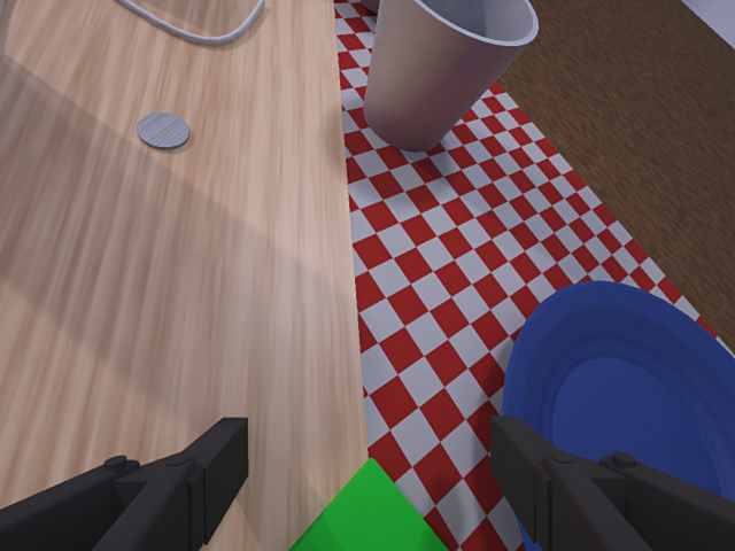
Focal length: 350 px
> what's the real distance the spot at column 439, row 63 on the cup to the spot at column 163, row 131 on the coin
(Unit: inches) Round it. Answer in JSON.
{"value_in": 5}
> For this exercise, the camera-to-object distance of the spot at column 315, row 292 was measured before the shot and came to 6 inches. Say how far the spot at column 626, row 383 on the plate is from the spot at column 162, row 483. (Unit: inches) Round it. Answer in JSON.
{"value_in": 8}
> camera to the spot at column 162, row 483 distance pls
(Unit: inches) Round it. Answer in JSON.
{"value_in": 3}
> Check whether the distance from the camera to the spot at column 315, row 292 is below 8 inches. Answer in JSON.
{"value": true}
